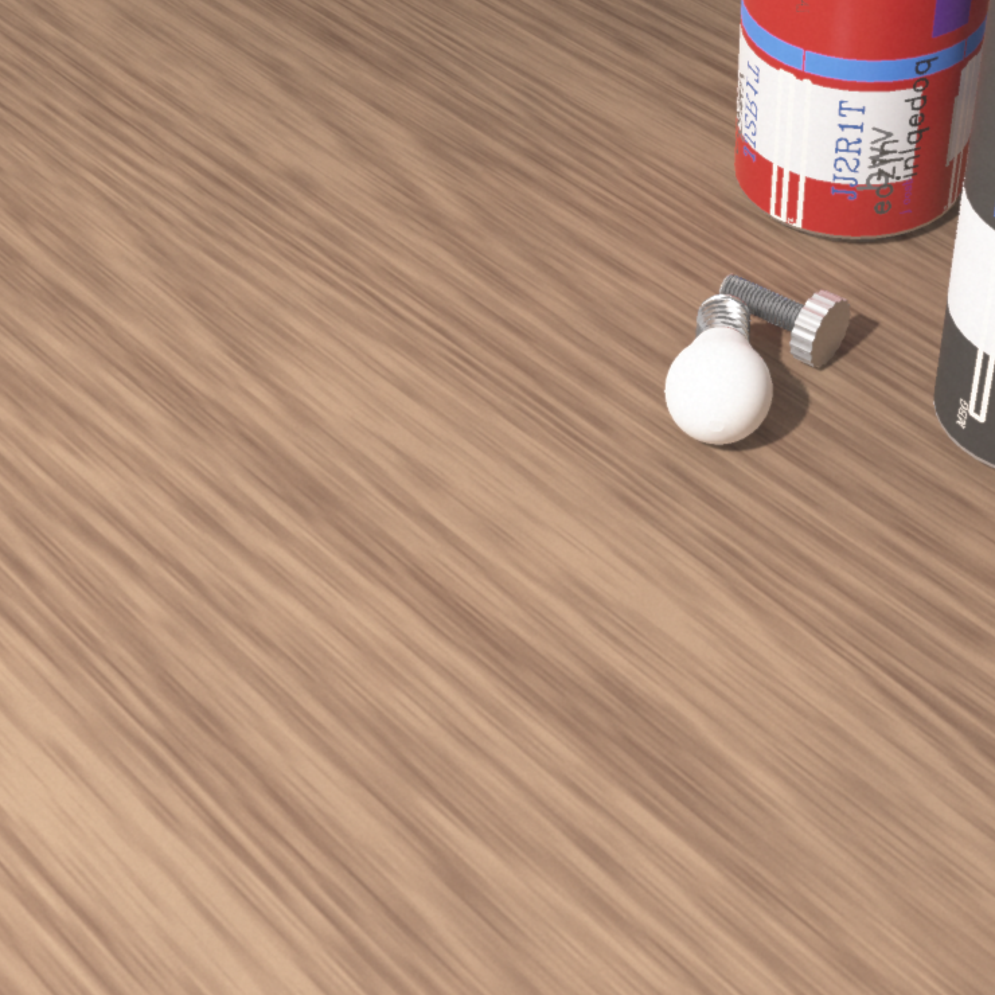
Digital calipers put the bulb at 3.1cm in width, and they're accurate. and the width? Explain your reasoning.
Real size ≈ 3.1 cm (from the question)
Answer: 3.1 cm
